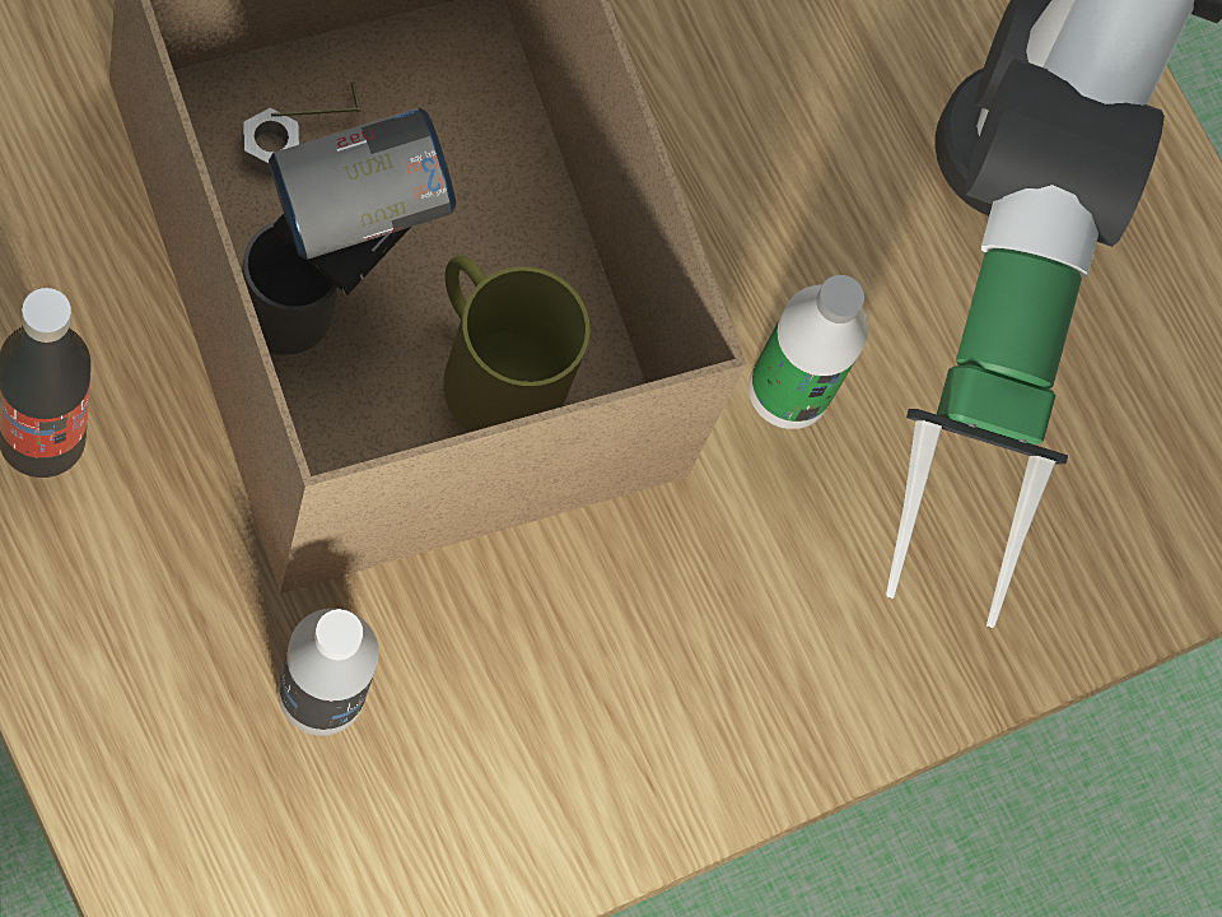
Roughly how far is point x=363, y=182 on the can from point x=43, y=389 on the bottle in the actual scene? 0.25 m
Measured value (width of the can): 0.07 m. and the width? 0.07 m
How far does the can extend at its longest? 0.11 m
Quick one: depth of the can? 2.33 m
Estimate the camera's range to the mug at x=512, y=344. 2.51 m
